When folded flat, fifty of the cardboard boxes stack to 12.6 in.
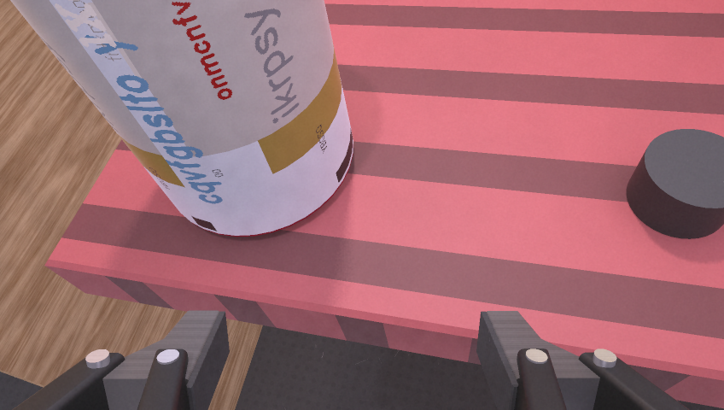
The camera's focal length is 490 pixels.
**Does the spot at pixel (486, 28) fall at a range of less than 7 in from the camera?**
no

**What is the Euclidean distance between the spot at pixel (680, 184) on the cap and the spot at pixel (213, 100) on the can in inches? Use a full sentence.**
Going straight from the spot at pixel (680, 184) on the cap to the spot at pixel (213, 100) on the can covers 5.3 in.

